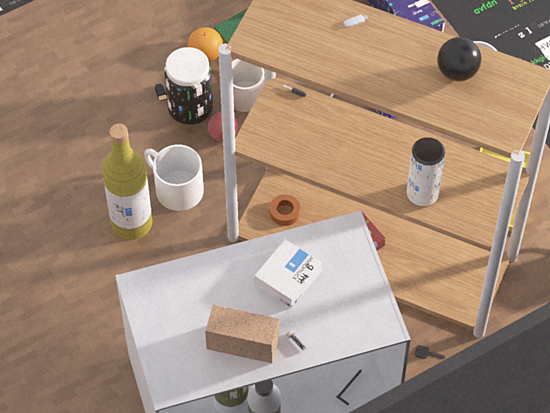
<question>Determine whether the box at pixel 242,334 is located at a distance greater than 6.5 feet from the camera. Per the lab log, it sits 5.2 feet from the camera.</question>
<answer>no</answer>
